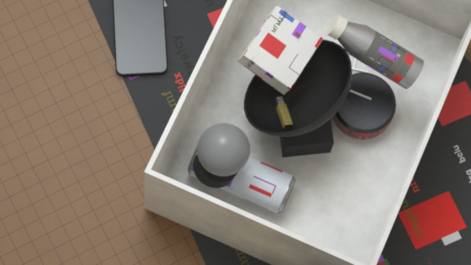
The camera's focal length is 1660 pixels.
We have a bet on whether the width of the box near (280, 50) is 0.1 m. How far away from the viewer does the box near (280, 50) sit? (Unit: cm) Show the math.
Real size ≈ 7.5 cm
Endpoints: (256, 33), (305, 66)
Size in pixels = sqrt((305 - 256)^2 + (66 - 33)^2) = 59 px
Distance from the camera = focal length * real size / size in pixels = 1660 * 7.5 / 59 = 211.0 cm
